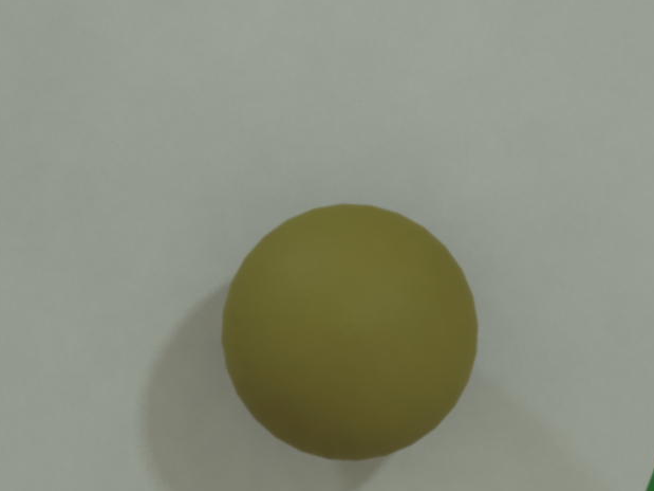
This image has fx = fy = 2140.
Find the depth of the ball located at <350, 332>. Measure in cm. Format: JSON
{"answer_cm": 31.2}
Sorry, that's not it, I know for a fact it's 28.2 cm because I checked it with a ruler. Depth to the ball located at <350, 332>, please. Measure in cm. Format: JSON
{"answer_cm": 28.2}
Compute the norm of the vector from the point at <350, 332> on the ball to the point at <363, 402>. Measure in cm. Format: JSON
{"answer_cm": 1}
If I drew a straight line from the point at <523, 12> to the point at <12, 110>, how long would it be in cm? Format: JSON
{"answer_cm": 7.8}
